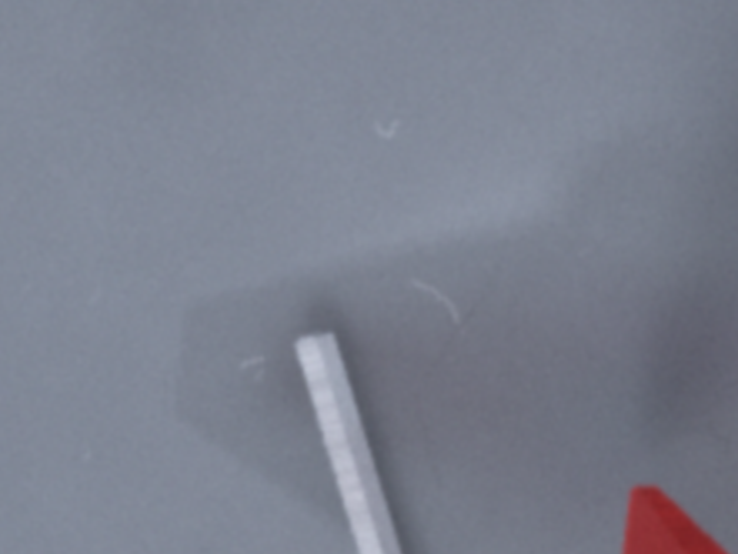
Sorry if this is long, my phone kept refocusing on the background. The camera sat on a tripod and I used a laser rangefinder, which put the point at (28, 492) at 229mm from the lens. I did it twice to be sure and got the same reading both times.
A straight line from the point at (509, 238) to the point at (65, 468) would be 102mm long.
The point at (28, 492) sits 229mm from the camera.
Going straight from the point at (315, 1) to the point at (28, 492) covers 116mm.
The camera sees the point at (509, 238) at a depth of 187mm.
